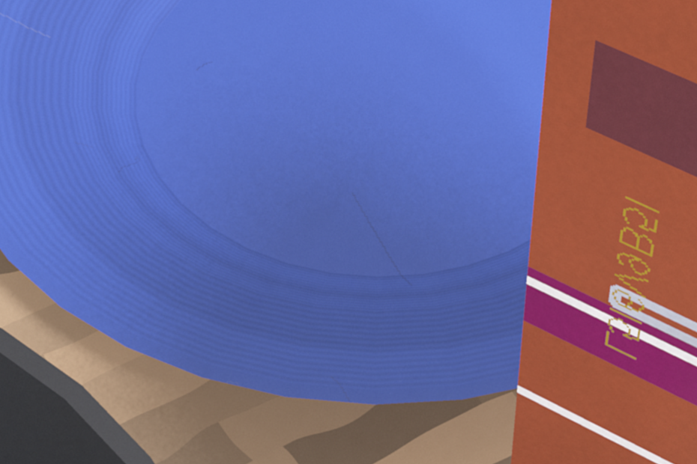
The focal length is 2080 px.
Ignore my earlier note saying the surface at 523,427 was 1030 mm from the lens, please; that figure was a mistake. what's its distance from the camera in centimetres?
23.6 cm
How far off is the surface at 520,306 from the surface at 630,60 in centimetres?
20.2 cm
